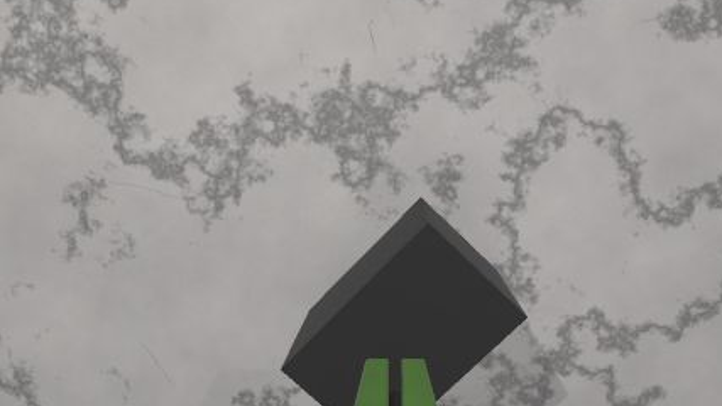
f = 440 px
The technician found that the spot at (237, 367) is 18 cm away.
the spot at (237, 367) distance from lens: 18 cm
